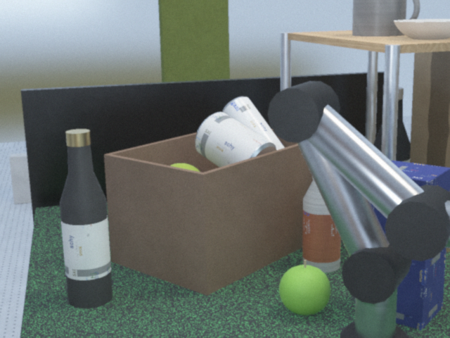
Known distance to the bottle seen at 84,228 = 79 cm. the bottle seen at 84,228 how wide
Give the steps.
Distance = 79.0 cm, as given
Edge pixels: (61, 220), (107, 217)
Size in pixels = √((107 - 61)² + (220 - 217)²) = 46 px
Focal length ≈ 680 px
Physical size = distance × size in pixels / focal length = 79.0 × 46 / 680 = 5.3 cm
